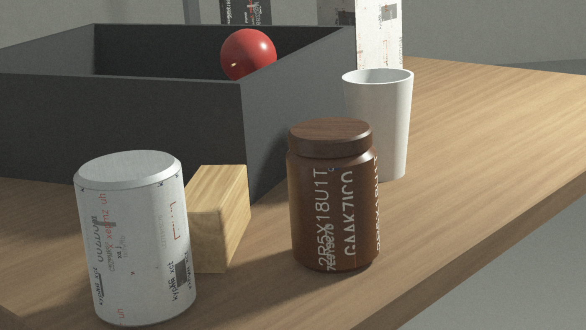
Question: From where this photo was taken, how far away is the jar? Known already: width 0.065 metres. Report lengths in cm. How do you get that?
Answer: True size = 6.5 cm (given)
Opposite edges: (288, 198), (377, 192)
Size in the image = √((377 - 288)² + (198 - 192)²) = 89 px
Focal length ≈ 790 px
Distance = focal length × true size / size in the image = 790 × 6.5 / 89 = 57.7 cm
